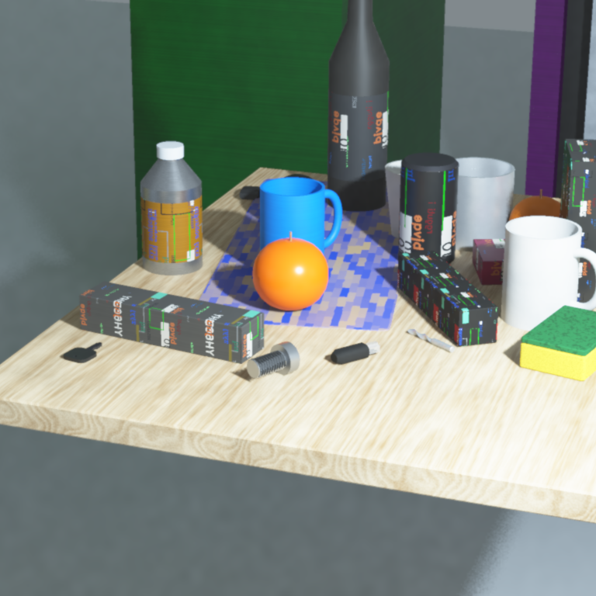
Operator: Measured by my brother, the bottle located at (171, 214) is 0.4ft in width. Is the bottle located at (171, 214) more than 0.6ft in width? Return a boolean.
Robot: false
